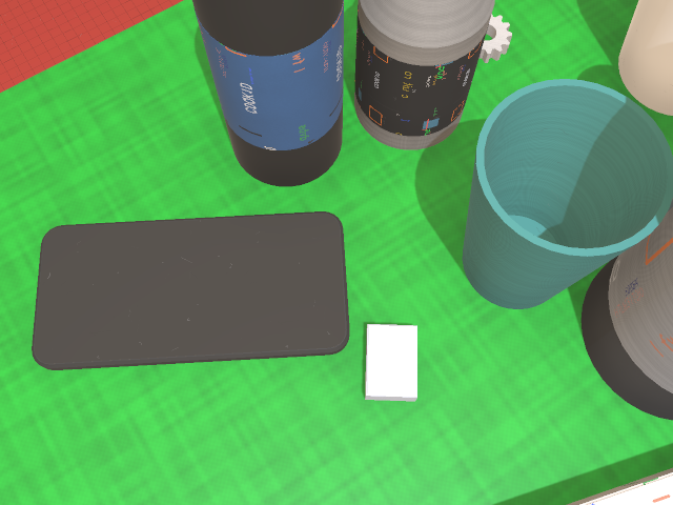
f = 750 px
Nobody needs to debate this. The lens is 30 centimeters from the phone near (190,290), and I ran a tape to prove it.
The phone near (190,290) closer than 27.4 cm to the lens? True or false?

False.

